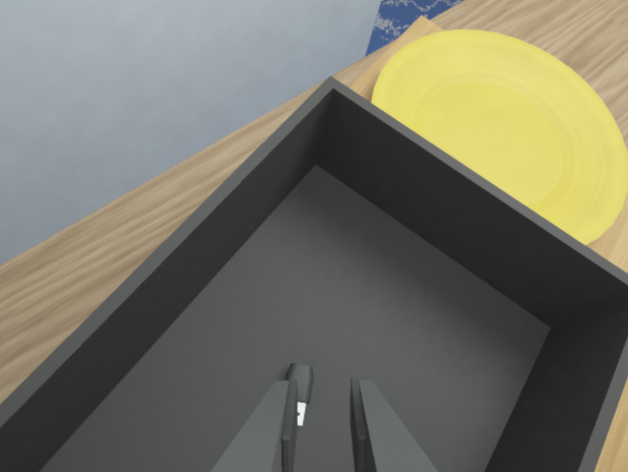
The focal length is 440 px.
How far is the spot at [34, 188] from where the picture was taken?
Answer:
Approximately 0.698 metres
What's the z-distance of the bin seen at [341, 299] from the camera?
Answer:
Approximately 0.281 metres
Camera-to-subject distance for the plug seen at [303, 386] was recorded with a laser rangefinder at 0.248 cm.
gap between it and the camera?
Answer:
I think there's been a mix-up: it looks like 0.248 metres, not 0.248 cm.
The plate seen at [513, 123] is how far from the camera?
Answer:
Approximately 0.357 metres
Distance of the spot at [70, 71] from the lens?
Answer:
Approximately 0.585 metres
